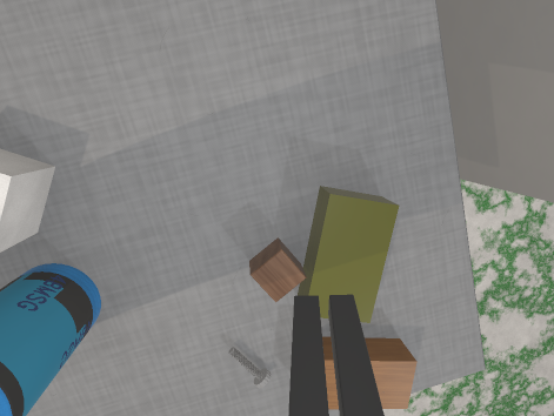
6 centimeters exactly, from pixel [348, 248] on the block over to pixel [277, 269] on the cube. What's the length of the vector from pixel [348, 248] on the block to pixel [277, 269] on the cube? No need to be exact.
Straight line: 6 centimeters.

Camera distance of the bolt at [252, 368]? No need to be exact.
It's 34 centimeters away.

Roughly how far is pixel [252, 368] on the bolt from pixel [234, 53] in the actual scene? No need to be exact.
I get 27 centimeters.

